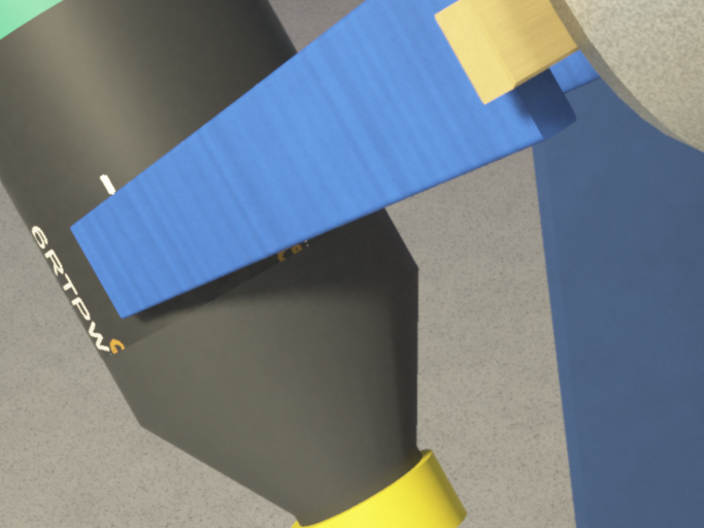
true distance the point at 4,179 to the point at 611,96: 83.9 cm
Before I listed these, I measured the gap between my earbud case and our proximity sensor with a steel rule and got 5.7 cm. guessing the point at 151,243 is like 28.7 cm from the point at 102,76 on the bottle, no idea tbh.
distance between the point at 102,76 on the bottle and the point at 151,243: 3.1 cm
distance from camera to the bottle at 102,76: 33 cm
